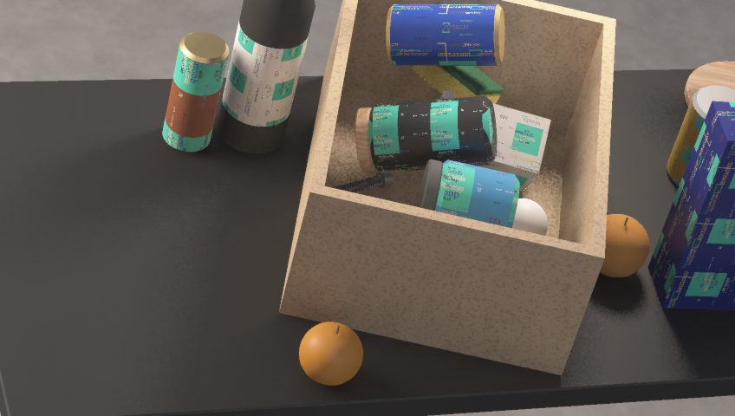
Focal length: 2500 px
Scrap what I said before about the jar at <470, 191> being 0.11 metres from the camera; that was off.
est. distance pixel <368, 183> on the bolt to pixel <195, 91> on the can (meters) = 0.22
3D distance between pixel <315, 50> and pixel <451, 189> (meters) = 1.54
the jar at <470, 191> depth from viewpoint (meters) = 2.56
